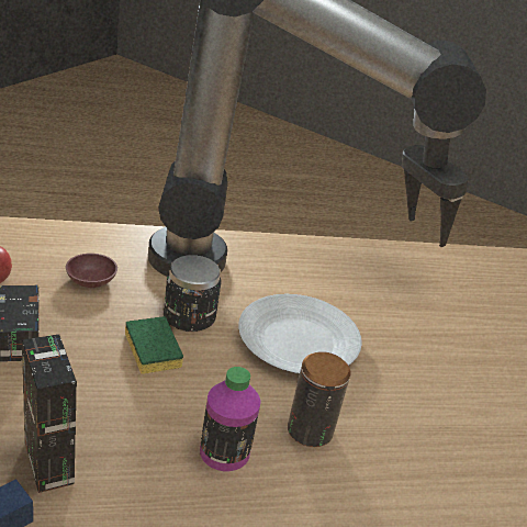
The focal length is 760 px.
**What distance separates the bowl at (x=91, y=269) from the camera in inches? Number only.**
50.4

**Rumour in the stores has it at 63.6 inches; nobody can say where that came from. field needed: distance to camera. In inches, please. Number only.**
50.4

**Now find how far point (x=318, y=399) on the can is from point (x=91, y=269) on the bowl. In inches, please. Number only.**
19.9

